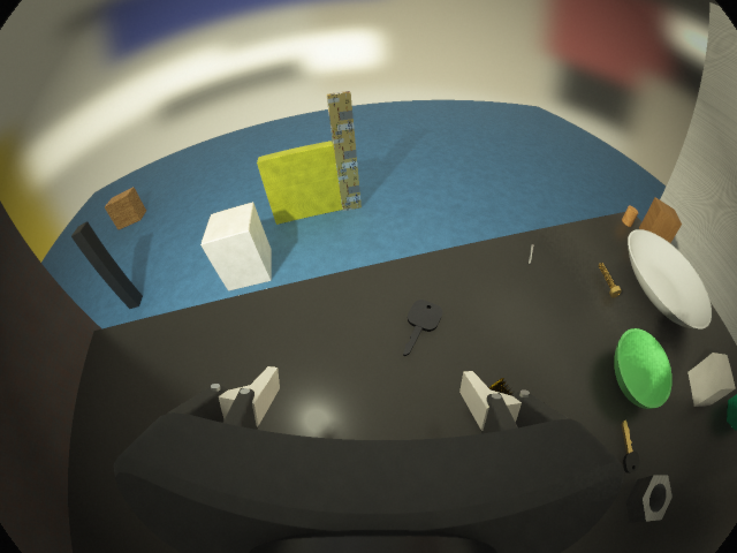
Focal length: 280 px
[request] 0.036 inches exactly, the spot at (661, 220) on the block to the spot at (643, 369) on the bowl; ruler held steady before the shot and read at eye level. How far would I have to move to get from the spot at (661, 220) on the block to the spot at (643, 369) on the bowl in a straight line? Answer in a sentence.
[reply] That 0.036 inches doesn't fit this picture. I'd estimate 10.3 inches.
